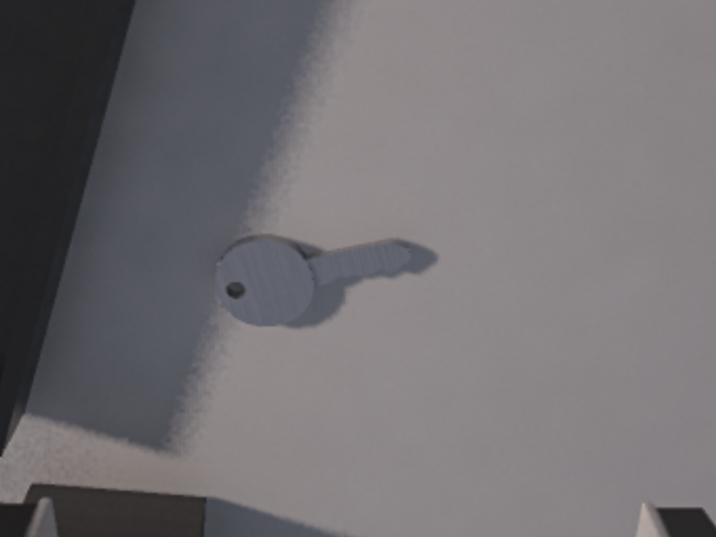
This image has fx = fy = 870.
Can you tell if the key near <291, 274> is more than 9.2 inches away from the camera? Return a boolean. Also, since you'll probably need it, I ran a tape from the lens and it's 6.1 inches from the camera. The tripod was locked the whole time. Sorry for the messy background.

False.

